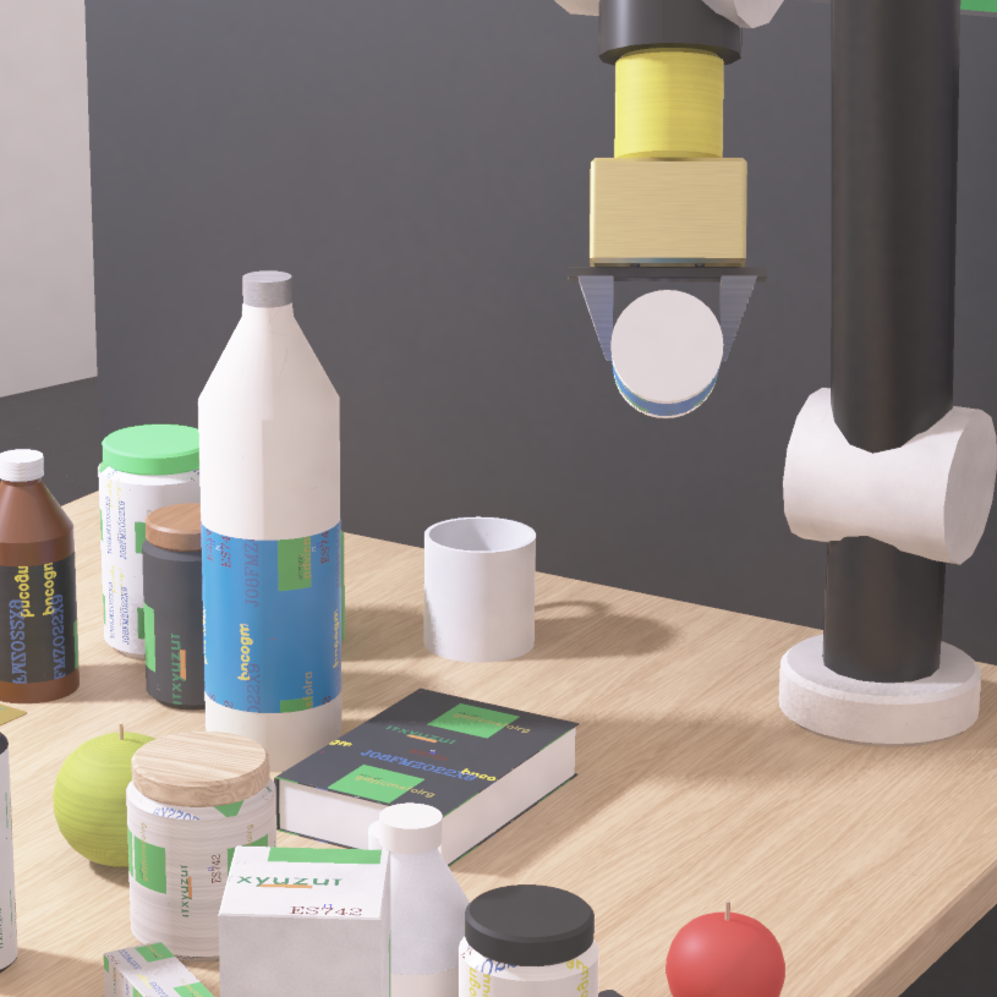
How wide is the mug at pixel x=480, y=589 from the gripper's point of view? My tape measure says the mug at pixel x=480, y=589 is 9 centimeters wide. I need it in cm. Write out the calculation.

True span ≈ 9.0 cm (given)
No estimate is needed, so the answer is 9.0 cm.
